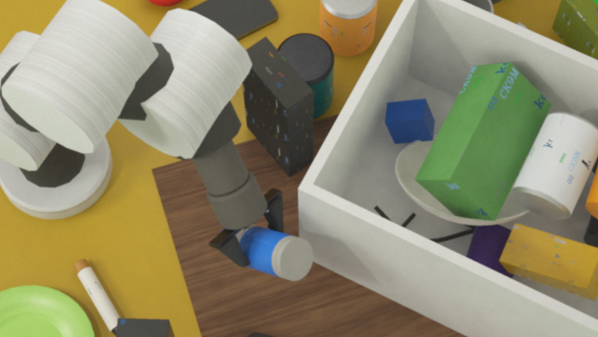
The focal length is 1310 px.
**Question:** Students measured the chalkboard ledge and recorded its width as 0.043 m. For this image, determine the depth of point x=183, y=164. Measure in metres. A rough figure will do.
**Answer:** 1.7 m.

